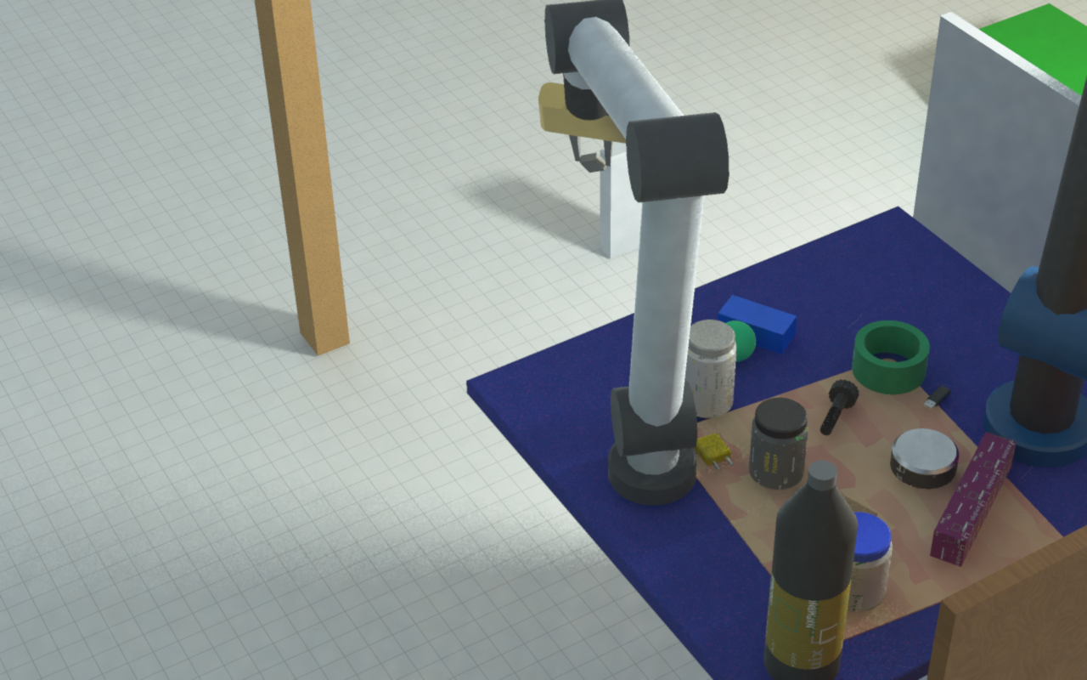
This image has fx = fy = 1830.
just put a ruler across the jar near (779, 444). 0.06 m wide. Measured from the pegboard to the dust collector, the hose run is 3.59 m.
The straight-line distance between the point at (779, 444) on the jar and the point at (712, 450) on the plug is 0.1 m.
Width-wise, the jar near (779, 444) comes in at 0.06 m.
